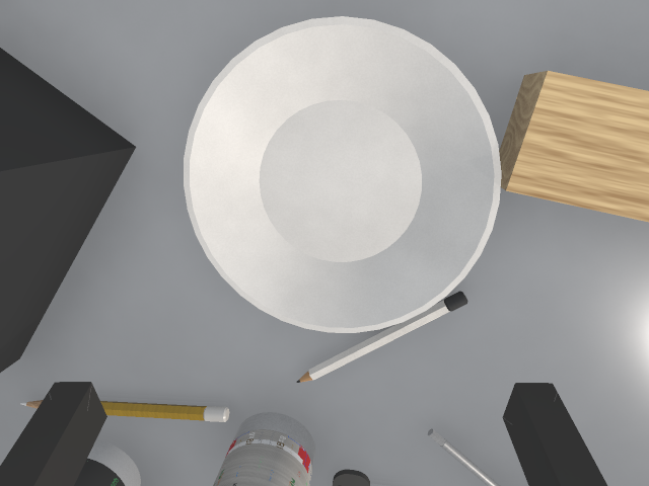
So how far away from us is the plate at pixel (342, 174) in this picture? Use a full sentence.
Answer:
In camera coordinates, the plate at pixel (342, 174) has a depth of 21.2 cm.
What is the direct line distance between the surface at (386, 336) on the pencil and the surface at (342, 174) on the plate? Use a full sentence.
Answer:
The 3D distance between the surface at (386, 336) on the pencil and the surface at (342, 174) on the plate comes to 9.1 cm.
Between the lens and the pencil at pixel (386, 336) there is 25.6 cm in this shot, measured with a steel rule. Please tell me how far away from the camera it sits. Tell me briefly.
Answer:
The depth of the pencil at pixel (386, 336) is 25.6 cm.
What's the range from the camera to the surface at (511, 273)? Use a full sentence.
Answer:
The surface at (511, 273) has a depth from the camera of 24.2 cm.
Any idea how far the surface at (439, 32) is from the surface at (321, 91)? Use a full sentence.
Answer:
The surface at (439, 32) and the surface at (321, 91) are 6.4 cm apart.
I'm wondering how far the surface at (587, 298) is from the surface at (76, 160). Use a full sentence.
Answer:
The vector from the surface at (76, 160) to the surface at (587, 298) has a length of 27.6 cm.
